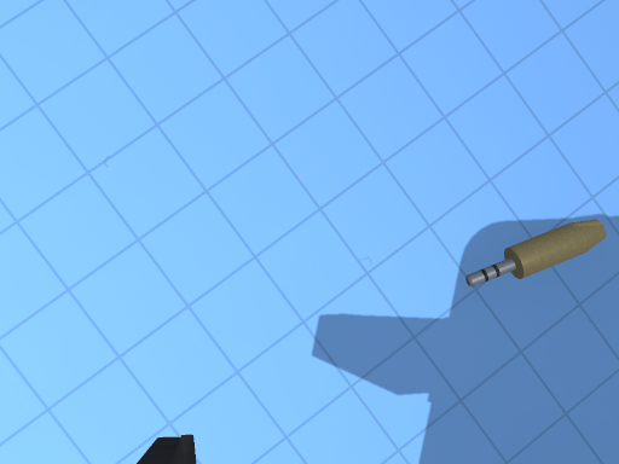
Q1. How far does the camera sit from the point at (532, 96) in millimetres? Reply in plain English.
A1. The camera sees the point at (532, 96) at a depth of 156 mm.

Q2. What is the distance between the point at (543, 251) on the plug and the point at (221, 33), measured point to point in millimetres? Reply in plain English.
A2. A string stretched from the point at (543, 251) on the plug to the point at (221, 33) would measure 105 mm.

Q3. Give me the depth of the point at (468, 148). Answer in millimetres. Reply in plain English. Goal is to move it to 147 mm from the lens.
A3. The distance from the camera to the point at (468, 148) is 153 mm.

